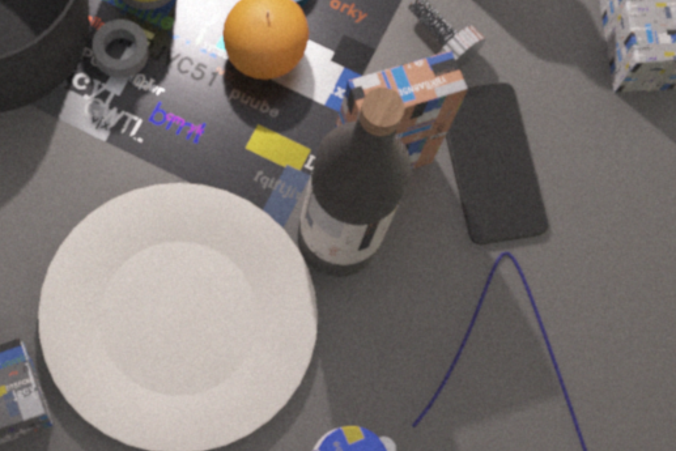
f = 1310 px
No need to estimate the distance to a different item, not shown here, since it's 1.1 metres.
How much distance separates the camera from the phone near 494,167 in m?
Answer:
1.244 metres
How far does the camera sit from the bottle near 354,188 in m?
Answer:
1.01 metres
